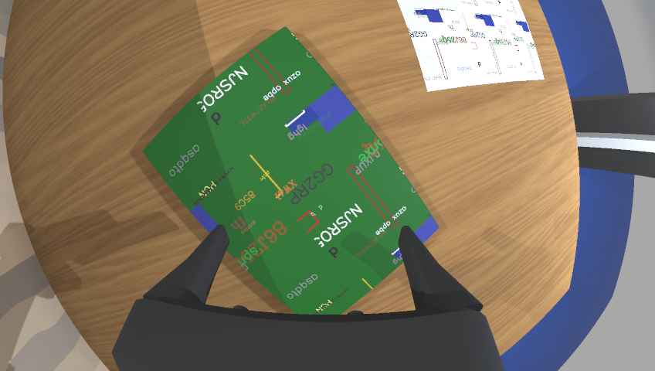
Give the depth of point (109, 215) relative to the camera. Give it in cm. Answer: 15.5
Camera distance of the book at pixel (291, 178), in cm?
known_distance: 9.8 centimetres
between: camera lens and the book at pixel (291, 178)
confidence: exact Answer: 9.8
